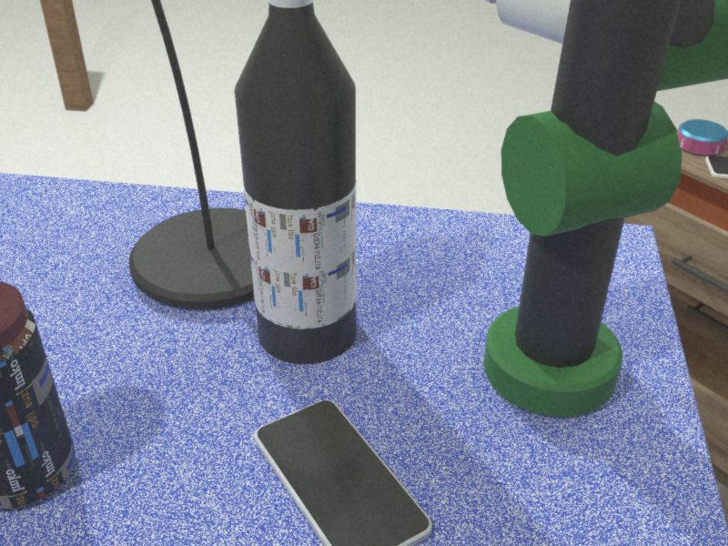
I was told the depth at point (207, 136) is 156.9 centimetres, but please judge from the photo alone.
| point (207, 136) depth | 309.2 centimetres |
